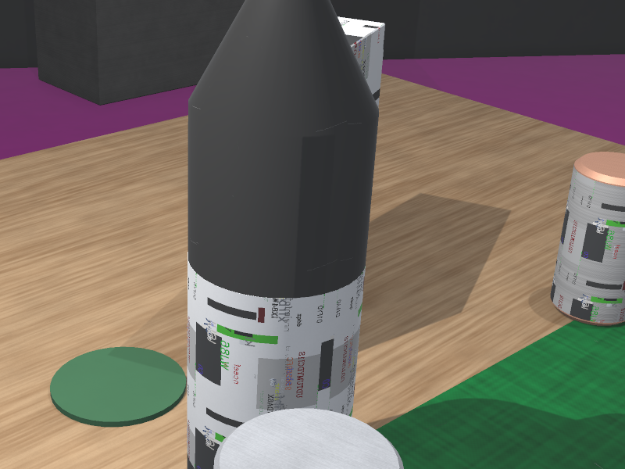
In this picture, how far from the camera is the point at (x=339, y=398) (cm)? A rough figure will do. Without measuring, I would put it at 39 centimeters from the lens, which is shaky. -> approximately 48 centimeters
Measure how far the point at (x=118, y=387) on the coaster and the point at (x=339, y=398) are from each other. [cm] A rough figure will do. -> approximately 21 centimeters
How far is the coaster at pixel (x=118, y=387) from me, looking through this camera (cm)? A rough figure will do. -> approximately 63 centimeters
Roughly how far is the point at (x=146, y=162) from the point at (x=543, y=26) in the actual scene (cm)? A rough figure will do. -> approximately 336 centimeters
